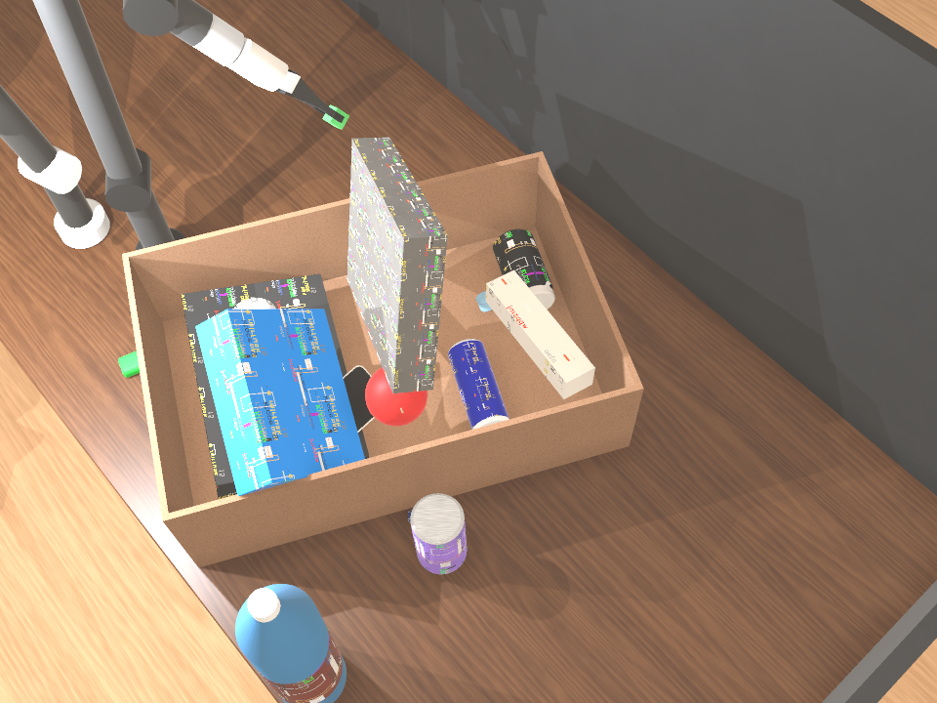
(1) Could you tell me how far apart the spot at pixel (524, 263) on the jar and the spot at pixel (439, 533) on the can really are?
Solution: 450 millimetres
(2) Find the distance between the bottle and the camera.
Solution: 1071 millimetres
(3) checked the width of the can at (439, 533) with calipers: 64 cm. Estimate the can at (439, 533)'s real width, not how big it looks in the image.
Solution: That 64 cm doesn't fit this picture. I'd estimate 64 millimetres.
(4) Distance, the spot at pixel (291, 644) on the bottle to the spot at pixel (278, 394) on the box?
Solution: 314 millimetres
